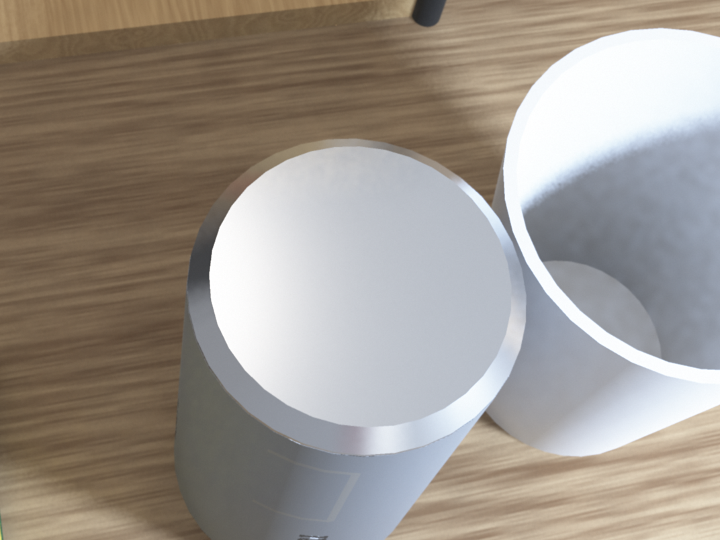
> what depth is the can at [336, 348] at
Roughly 24.6 centimetres.
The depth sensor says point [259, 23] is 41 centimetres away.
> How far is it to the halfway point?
Going by the figure you gave, it's 20.5 centimetres.
